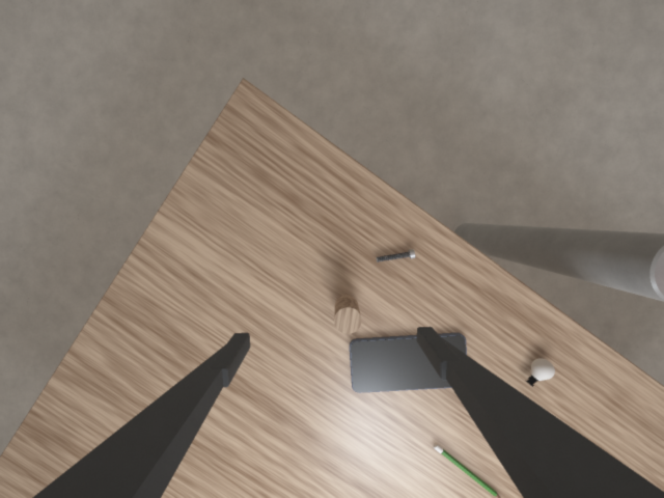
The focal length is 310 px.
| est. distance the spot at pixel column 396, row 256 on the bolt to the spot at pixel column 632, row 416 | 403 mm |
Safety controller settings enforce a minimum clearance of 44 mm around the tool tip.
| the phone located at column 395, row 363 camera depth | 419 mm |
